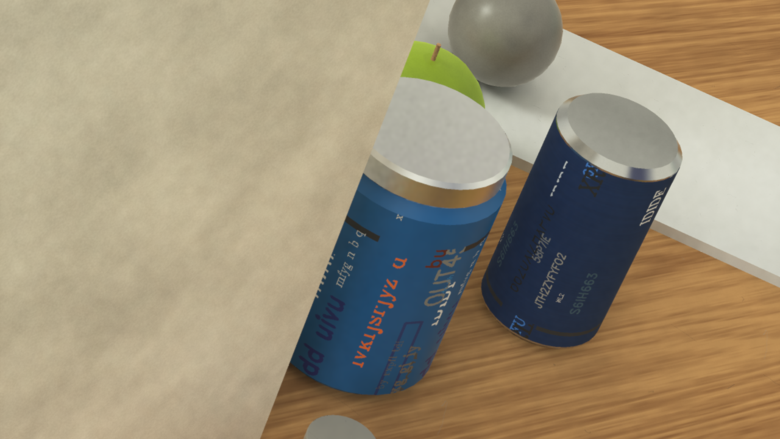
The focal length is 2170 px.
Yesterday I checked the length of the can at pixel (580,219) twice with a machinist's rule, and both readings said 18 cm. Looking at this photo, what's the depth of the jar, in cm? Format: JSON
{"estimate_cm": 131.5}
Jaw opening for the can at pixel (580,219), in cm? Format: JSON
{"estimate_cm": 8.8}
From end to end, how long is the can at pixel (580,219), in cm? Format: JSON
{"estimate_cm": 18}
